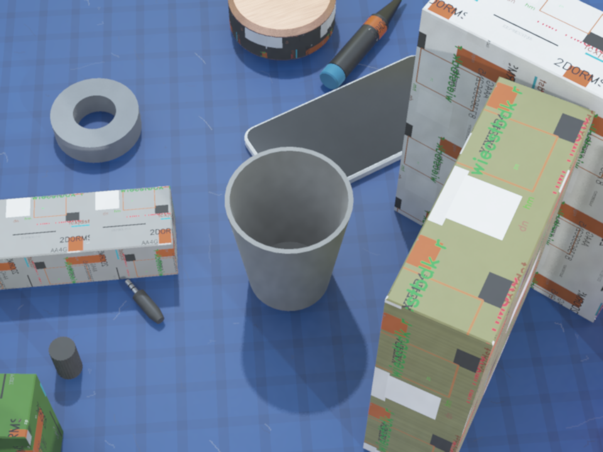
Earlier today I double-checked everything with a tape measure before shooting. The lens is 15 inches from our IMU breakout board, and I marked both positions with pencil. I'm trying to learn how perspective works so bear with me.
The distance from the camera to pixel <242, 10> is 33 inches.
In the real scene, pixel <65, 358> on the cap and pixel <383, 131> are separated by 11 inches, point to point.
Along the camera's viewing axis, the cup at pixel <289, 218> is 29 inches out.
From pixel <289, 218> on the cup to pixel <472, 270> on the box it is 9 inches.
